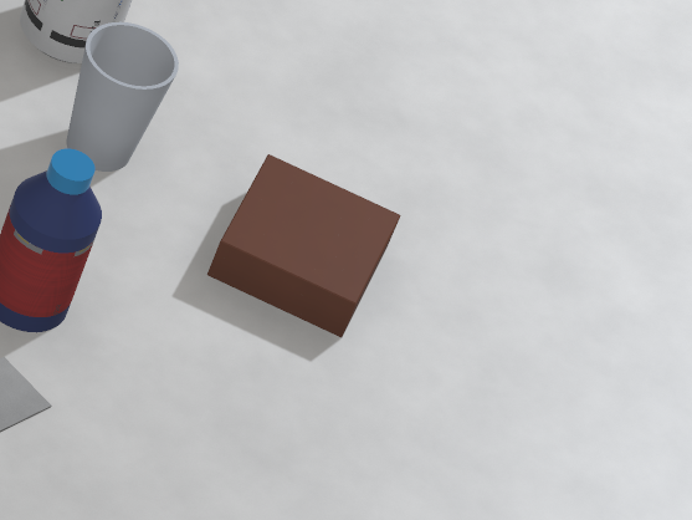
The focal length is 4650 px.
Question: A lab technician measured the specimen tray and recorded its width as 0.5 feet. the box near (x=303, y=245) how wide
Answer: 0.3 feet

